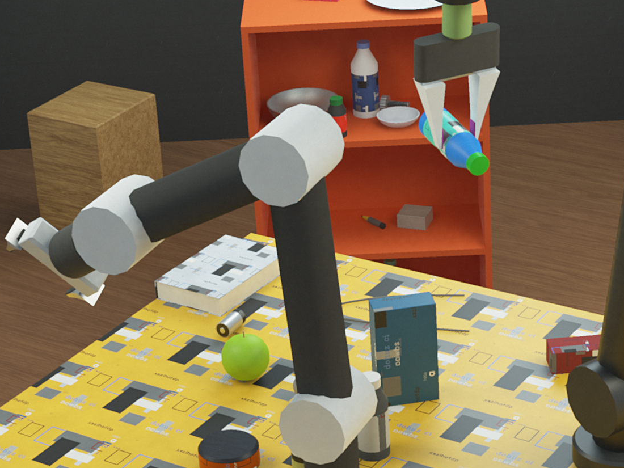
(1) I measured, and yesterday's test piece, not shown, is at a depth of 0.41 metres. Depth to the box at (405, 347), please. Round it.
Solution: 2.8 metres
